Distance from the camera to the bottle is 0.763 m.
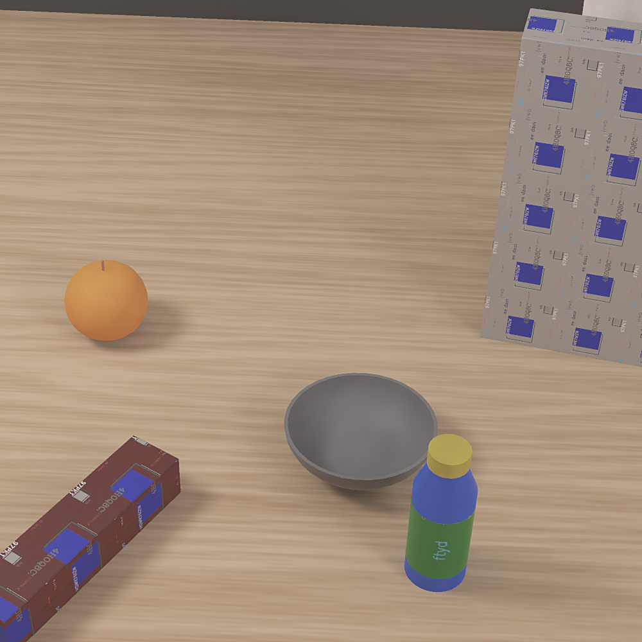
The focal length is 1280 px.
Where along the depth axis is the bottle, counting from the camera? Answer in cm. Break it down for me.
Depth = 76.3 cm (your figure)
There's nothing to calculate: the depth is 76.3 cm.
